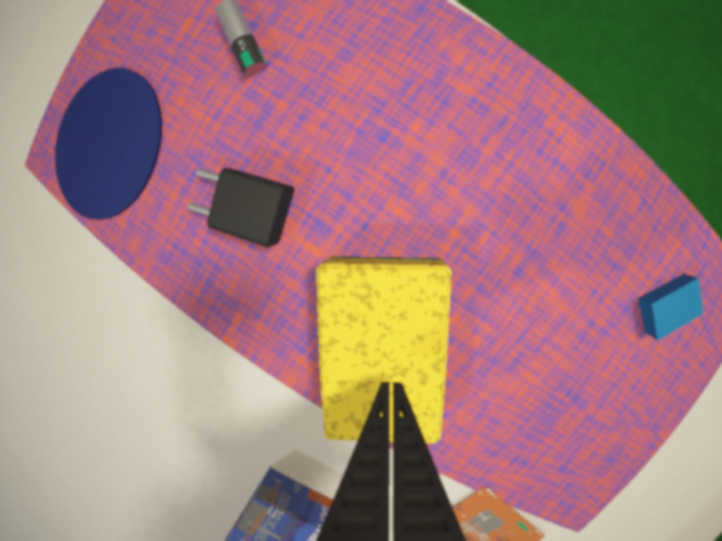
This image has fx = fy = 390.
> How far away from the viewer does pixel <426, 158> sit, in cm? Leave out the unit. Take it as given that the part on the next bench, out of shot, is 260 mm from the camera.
19.2
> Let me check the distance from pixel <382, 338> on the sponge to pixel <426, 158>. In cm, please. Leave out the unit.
9.4
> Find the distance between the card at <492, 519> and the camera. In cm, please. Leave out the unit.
22.6
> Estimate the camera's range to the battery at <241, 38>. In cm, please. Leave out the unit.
17.7
